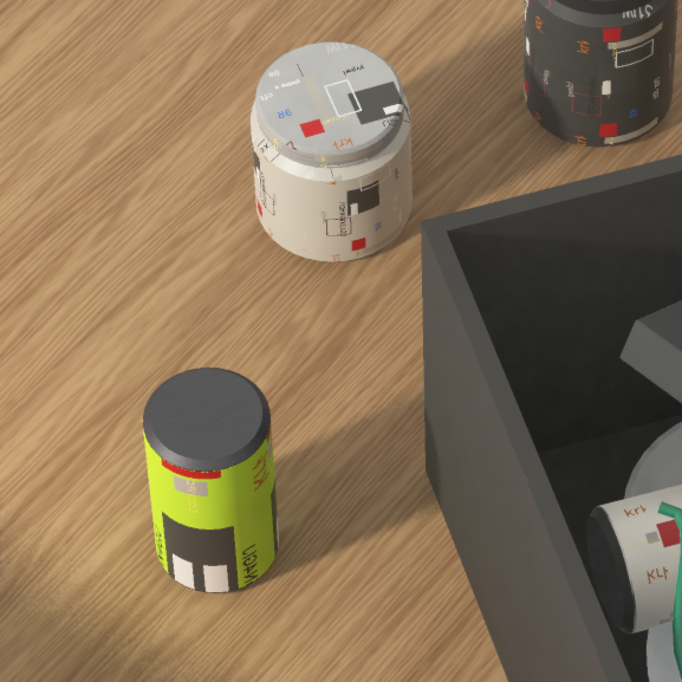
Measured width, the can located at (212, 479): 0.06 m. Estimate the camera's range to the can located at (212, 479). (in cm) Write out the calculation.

Actual size: about 6.0 cm (given)
Opposite edges: (149, 484), (273, 475)
Size in pixels = sqrt((273 - 149)^2 + (484 - 475)^2) = 124 px
Focal length: about 4360 px
Depth = focal length * actual size / size in pixels = 4360 * 6.0 / 124 = 211.0 cm
